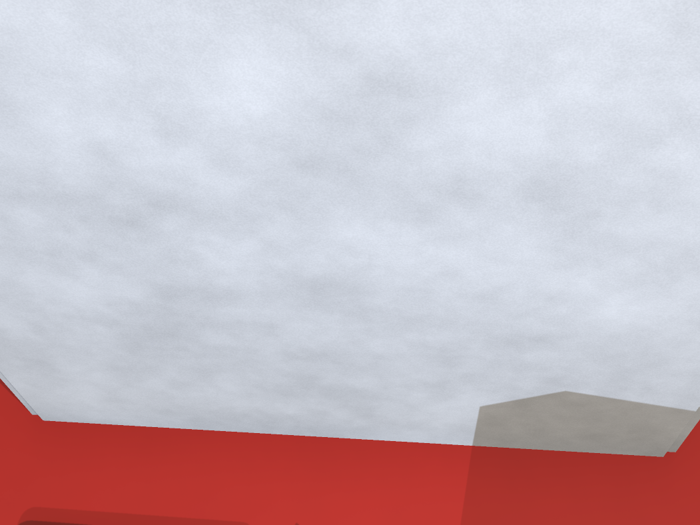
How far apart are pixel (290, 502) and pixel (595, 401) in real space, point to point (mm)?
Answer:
Around 194 millimeters
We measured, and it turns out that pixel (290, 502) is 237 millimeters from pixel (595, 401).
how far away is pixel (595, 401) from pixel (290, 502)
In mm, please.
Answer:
237 millimeters
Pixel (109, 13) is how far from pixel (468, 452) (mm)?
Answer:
Around 472 millimeters
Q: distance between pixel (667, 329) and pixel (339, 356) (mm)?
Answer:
Around 200 millimeters
